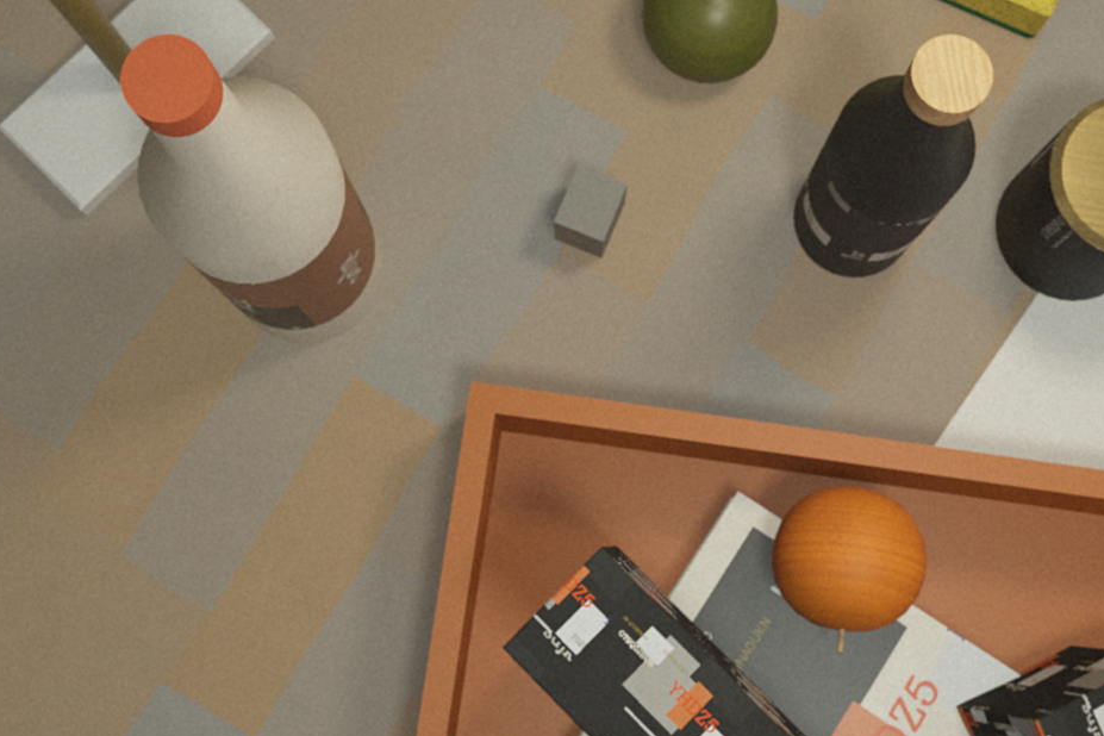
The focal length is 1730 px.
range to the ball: 0.816 meters
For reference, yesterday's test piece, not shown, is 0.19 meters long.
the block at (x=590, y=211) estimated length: 0.038 meters
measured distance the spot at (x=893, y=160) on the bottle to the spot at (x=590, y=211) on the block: 0.178 meters
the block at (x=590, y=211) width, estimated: 0.027 meters
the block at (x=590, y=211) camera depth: 0.825 meters
